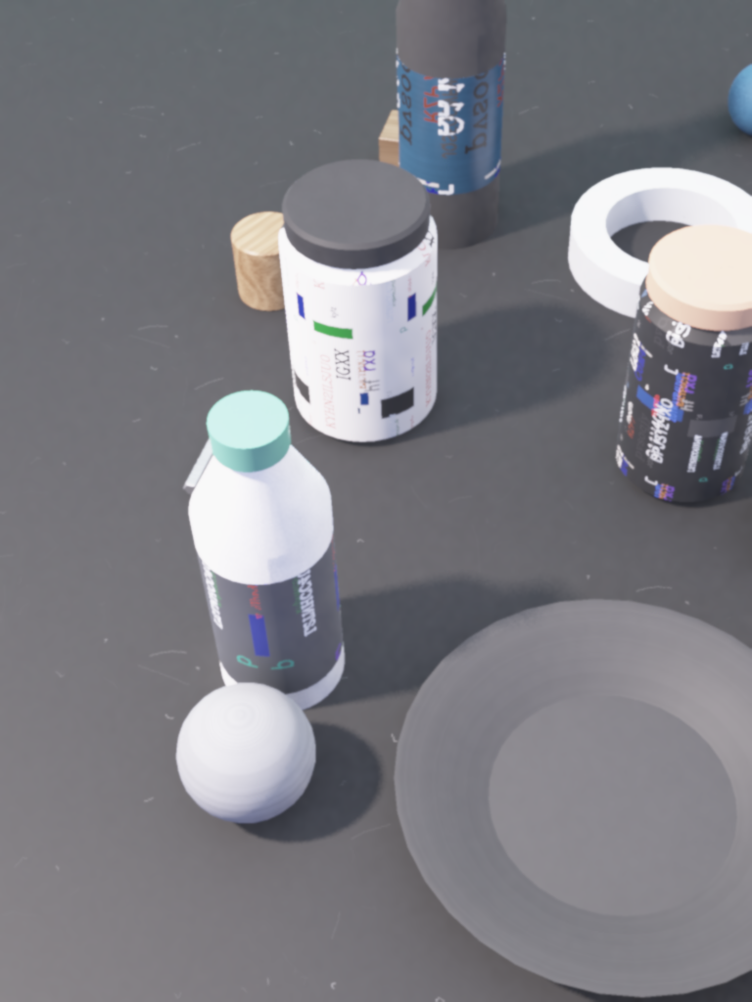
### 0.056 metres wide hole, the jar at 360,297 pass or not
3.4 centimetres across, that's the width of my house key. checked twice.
No

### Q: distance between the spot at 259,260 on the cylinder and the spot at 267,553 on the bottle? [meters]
I'd say 0.282 metres.

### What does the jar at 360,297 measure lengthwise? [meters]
My estimate is 0.142 metres.

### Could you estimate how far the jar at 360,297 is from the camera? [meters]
Looks like 0.629 metres.

